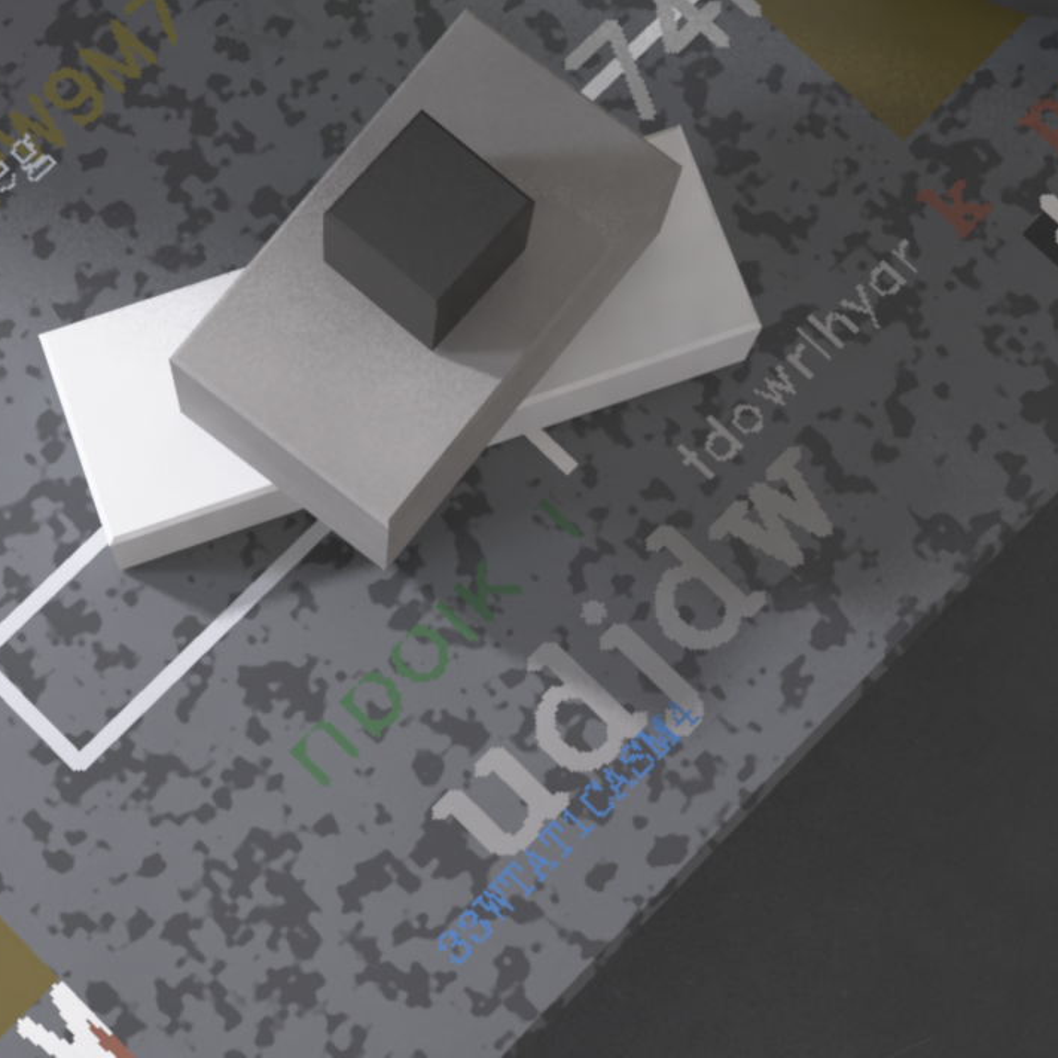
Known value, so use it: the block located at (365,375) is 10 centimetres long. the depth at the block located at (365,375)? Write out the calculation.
Actual span = 10.0 cm (given)
Opposite edges: (266, 477), (579, 91)
Span in pixels = √((579 − 266)² + (477 − 91)²) = 497 px
Focal length ≈ 2520 px
Distance = focal length × actual span / span in pixels = 2520 × 10.0 / 497 = 50.7 cm
